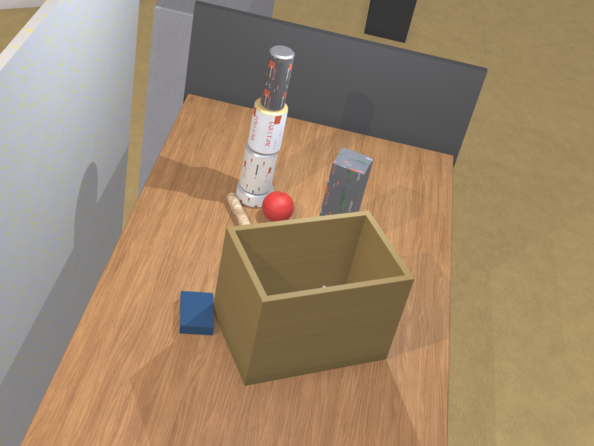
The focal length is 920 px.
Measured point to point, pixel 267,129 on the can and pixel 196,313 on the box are 45 cm apart.
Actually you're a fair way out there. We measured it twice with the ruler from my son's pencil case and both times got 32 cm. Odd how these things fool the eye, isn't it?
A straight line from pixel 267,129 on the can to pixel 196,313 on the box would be 32 cm long.
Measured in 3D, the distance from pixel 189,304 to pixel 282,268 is 14 cm.
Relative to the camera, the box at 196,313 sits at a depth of 129 cm.
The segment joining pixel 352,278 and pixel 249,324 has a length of 23 cm.
